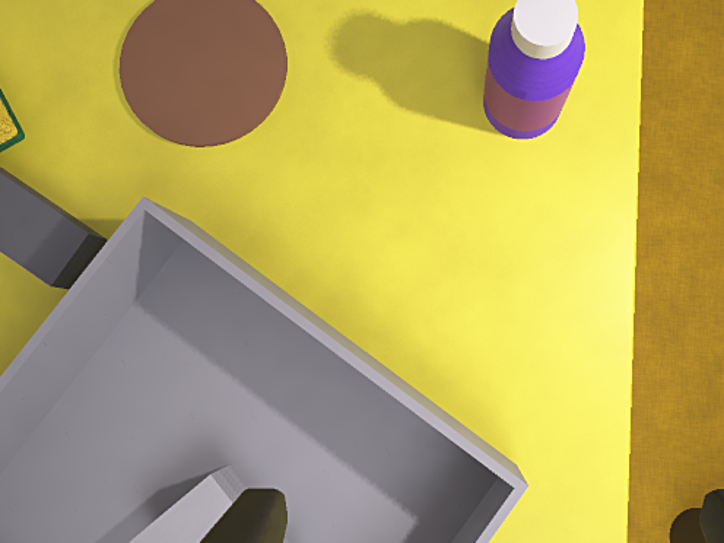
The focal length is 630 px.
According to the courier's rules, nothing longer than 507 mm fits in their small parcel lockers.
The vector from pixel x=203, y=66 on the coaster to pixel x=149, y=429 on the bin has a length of 225 mm.
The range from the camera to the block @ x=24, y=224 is 399 mm.
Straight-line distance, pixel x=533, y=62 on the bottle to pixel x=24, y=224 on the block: 304 mm.
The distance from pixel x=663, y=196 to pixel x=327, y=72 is 777 mm.
